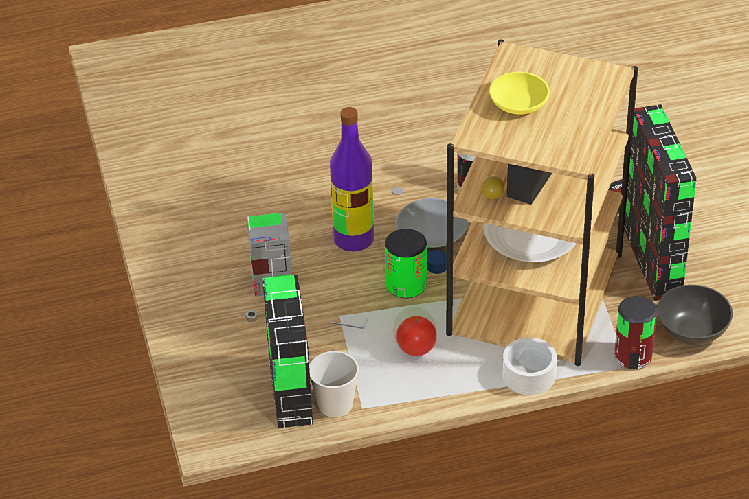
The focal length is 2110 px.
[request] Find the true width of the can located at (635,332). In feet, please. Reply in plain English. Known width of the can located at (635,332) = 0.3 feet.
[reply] In reality, the can located at (635,332) is 0.3 feet wide.
